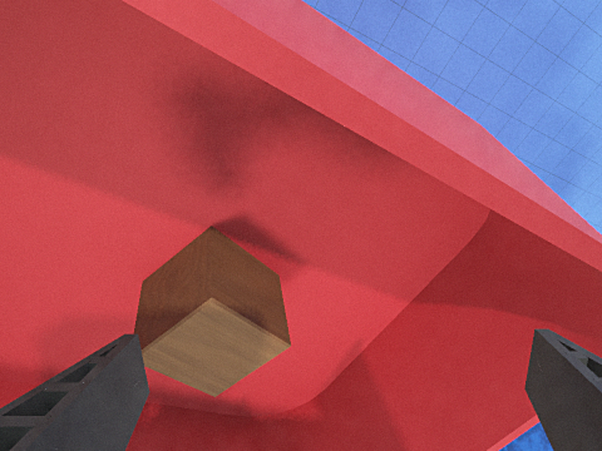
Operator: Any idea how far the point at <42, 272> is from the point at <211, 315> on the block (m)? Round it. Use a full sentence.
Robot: As the crow flies, the point at <211, 315> on the block to the point at <42, 272> is 0.08m.
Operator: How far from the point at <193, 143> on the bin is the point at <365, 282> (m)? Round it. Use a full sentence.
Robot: The distance from the point at <193, 143> on the bin to the point at <365, 282> is 0.11m.
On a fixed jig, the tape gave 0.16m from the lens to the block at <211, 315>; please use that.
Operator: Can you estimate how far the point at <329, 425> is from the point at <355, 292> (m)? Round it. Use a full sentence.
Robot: A string stretched from the point at <355, 292> to the point at <329, 425> would measure 0.09m.
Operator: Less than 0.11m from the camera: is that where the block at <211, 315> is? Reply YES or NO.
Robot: NO
